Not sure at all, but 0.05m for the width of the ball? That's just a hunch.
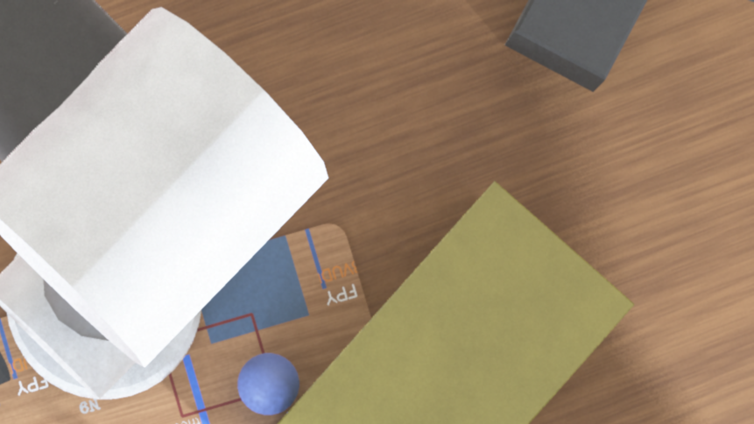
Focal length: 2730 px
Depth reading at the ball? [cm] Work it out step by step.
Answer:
True size ≈ 3.9 cm
Opposite edges: (246, 405), (290, 362)
Size in pixels = √((290 - 246)² + (405 - 362)²) = 62 px
Depth = focal length · true size / size in pixels = 2730 · 3.9 / 62 = 171.7 cm
